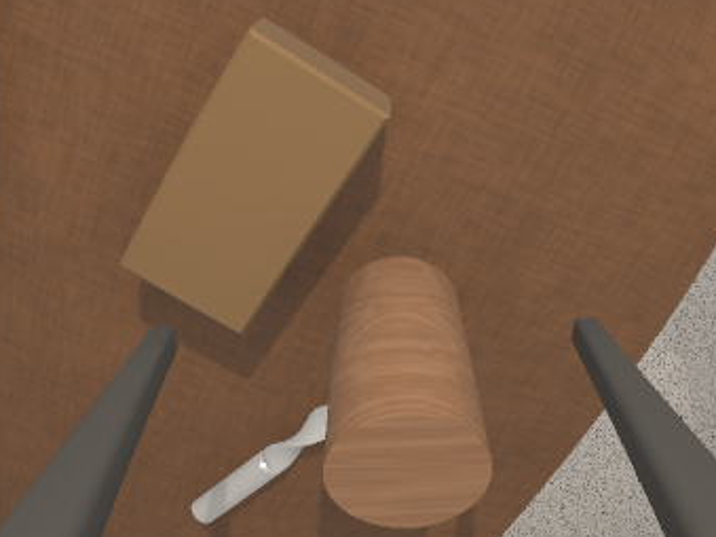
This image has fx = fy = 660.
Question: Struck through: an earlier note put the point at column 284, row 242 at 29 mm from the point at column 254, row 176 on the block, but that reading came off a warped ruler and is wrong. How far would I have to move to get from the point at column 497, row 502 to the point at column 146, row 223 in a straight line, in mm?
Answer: Approx. 186 millimeters

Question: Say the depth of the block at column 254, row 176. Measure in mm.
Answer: Approx. 177 millimeters

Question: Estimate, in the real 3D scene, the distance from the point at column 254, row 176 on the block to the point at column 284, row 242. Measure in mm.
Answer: Approx. 21 millimeters

